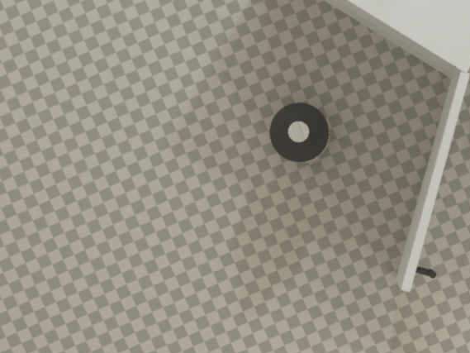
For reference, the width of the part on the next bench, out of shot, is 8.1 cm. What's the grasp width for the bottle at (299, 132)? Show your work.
Depth ~ 483.9 cm
Endpoints: (269, 132), (329, 132)
Size in the image = 329 - 269 = 60 px
Focal length ~ 3280 px
Physical size = depth * size in the image / focal length = 483.9 * 60 / 3280 = 8.9 cm
